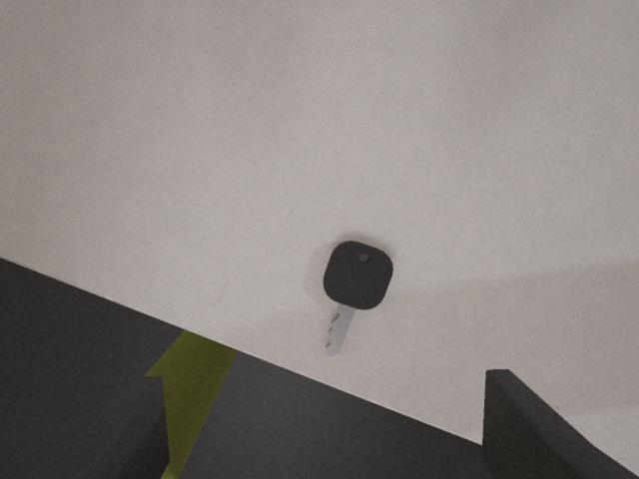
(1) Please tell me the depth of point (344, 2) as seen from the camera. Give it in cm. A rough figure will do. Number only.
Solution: 16
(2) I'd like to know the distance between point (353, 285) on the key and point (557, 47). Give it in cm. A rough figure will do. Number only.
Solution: 13
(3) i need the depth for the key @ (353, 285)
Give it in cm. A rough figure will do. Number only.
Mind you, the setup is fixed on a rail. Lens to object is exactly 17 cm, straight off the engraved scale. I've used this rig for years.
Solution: 17
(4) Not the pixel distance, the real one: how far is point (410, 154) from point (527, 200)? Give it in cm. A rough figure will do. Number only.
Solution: 5
